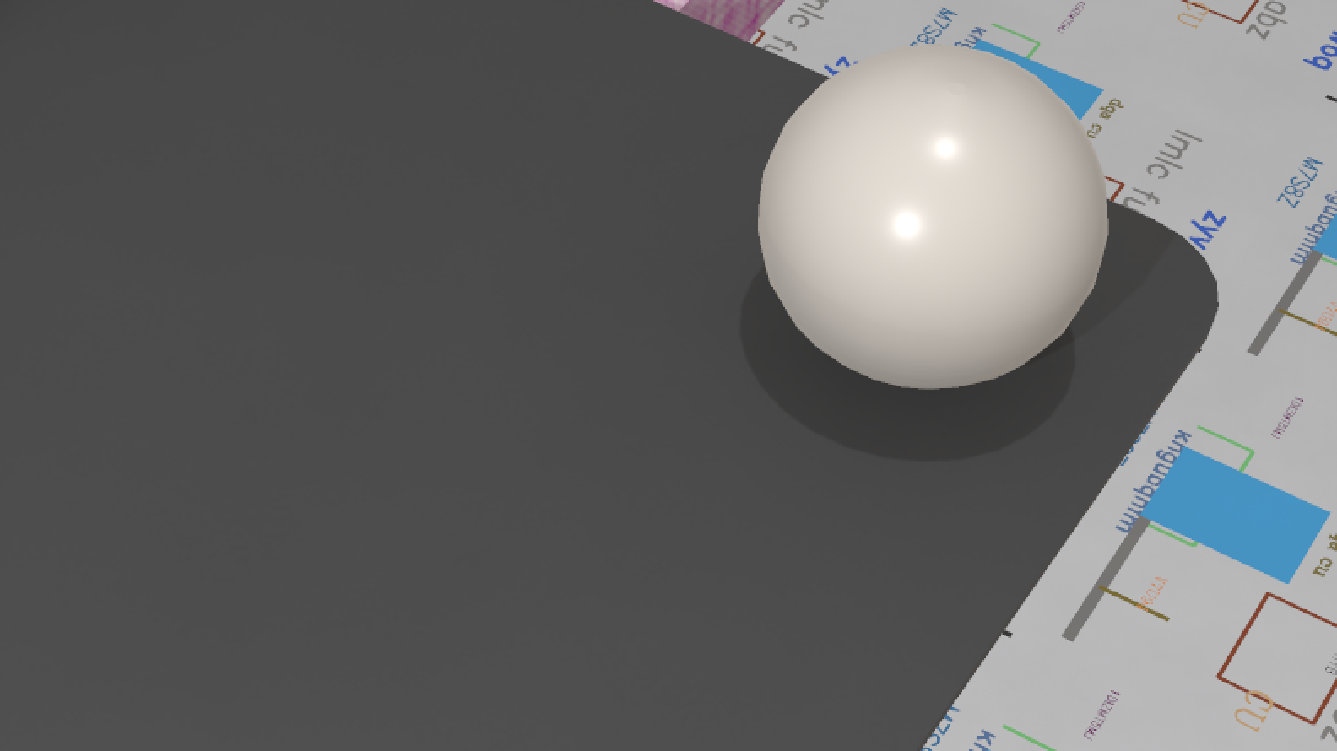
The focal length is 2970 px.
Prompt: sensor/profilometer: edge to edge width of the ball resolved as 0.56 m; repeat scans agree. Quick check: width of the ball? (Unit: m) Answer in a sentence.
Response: That 0.56 m doesn't fit this picture. I'd estimate 0.042 m.

